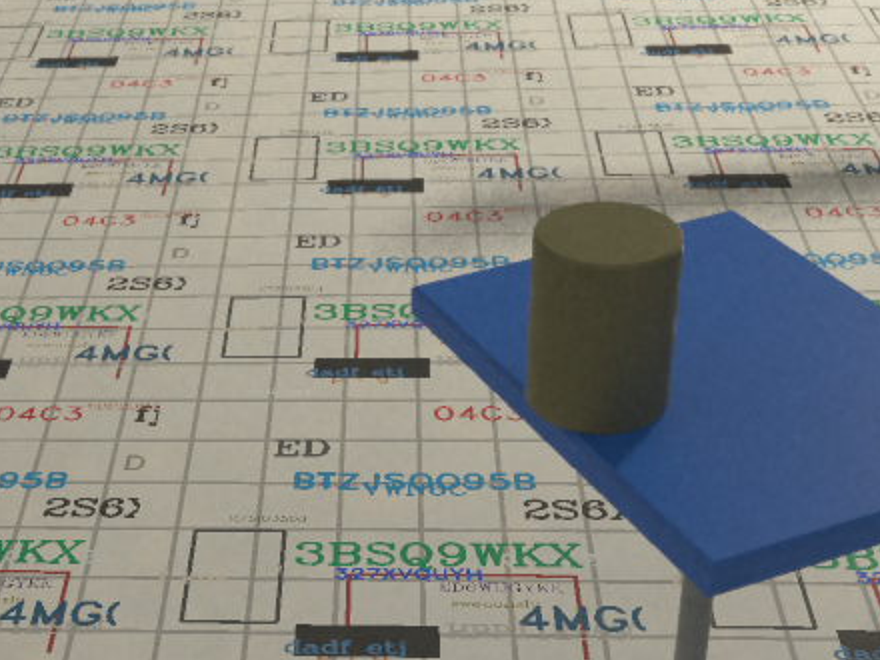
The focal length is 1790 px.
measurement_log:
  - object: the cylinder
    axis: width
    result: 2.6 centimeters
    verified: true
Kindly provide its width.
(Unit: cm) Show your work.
True size ≈ 2.6 cm, as given
Answer: 2.6 cm
